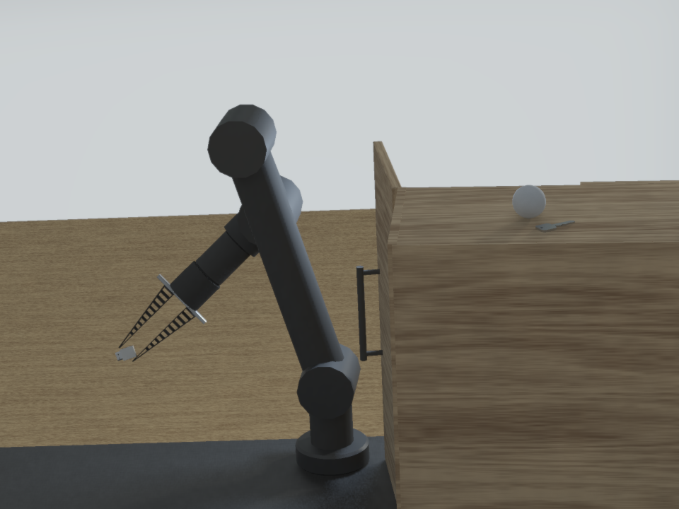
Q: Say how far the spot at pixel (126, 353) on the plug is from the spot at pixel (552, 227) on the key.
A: 0.86 m
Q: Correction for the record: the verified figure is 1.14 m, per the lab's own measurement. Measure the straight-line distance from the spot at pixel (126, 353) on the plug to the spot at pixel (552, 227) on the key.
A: 1.14 m
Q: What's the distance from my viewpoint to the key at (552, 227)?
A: 2.92 m
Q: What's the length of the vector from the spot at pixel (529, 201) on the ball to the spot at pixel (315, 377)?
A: 0.81 m
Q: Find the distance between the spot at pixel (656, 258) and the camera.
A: 2.85 m
